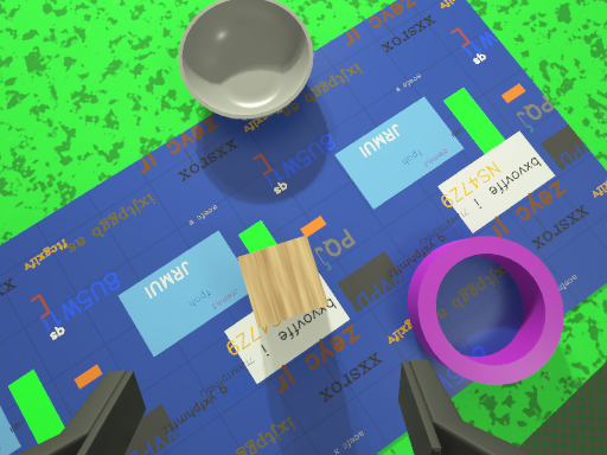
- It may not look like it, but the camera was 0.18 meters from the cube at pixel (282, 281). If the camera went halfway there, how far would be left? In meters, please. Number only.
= 0.09
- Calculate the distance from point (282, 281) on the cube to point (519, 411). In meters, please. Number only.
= 0.17
